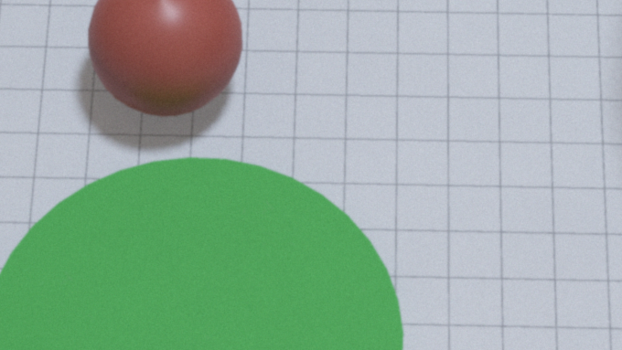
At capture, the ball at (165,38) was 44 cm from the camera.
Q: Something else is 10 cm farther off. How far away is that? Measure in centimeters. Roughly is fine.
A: 54
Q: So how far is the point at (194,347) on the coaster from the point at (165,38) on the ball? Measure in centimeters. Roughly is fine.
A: 6
